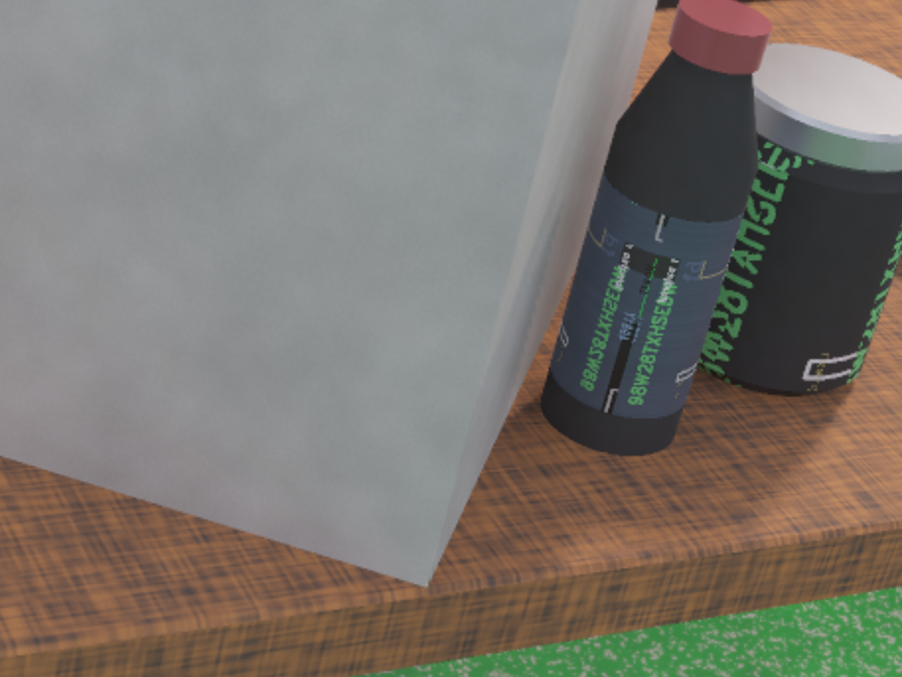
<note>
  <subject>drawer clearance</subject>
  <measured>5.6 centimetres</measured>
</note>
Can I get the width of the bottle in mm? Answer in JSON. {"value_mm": 46}
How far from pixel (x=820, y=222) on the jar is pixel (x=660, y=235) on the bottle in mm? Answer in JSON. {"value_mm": 82}
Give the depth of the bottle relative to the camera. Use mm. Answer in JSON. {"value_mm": 691}
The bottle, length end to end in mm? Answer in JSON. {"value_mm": 154}
